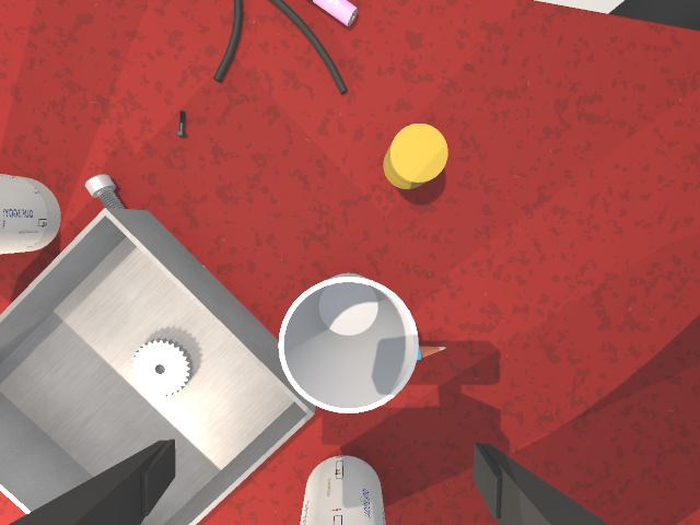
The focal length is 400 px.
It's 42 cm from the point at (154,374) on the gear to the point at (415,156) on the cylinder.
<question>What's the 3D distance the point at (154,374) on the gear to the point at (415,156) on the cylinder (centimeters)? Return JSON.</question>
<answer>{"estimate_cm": 42}</answer>
